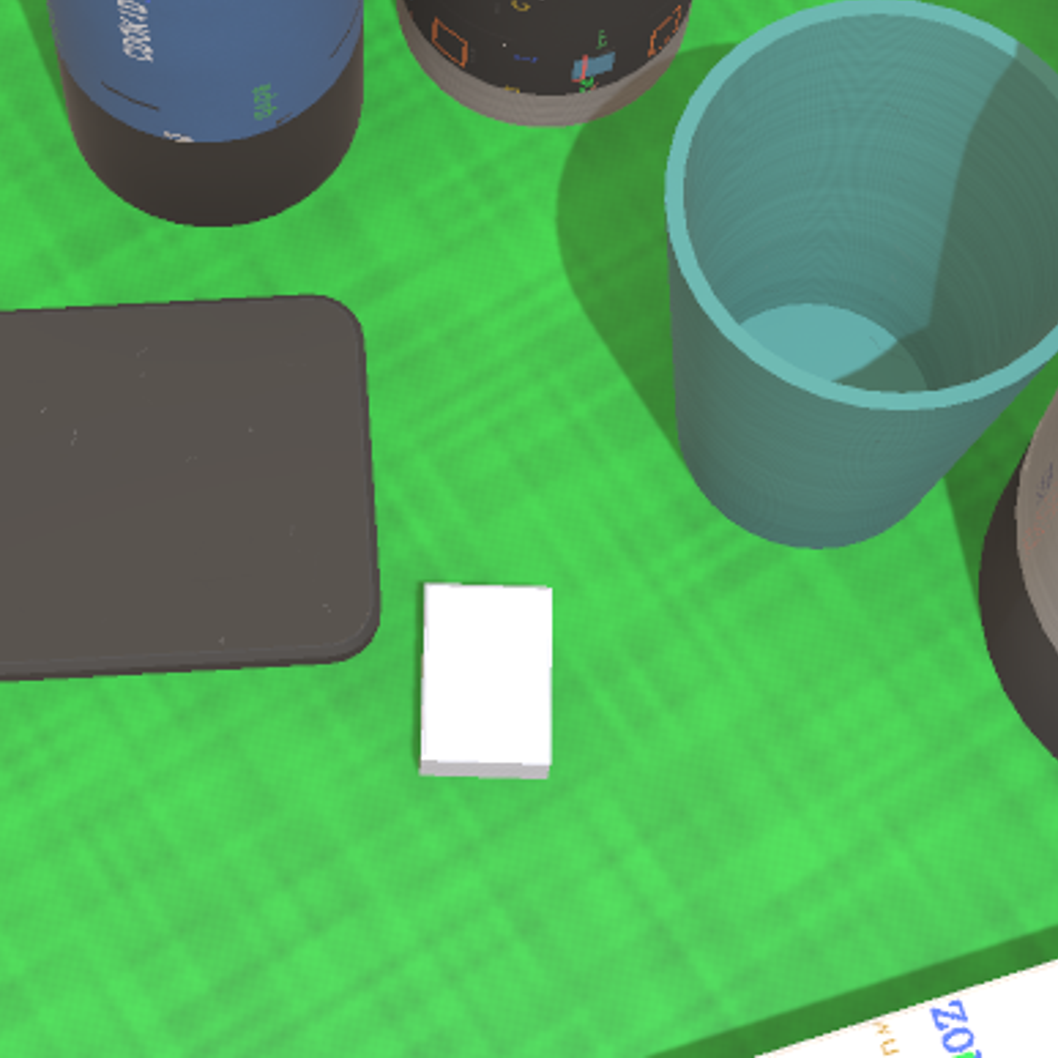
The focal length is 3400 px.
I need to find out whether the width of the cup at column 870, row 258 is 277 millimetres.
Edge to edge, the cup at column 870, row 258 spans 72 millimetres.
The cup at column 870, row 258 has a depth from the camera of 645 millimetres.
